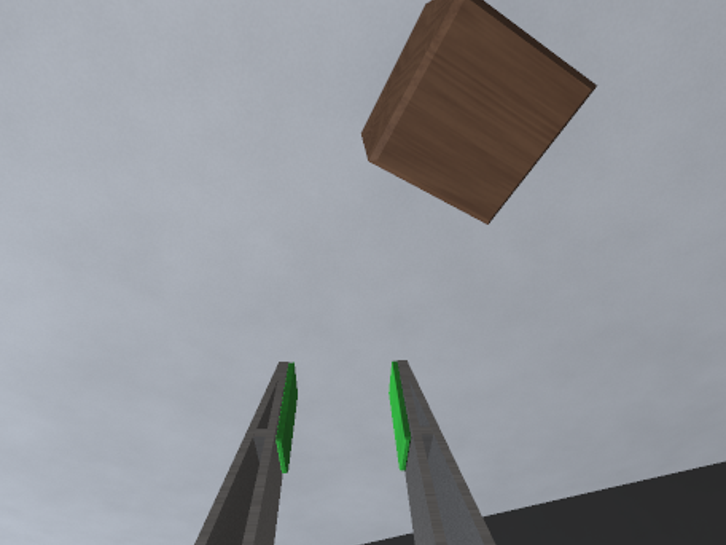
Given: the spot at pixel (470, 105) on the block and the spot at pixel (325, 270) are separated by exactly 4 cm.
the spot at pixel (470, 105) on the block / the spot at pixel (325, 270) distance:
4 cm
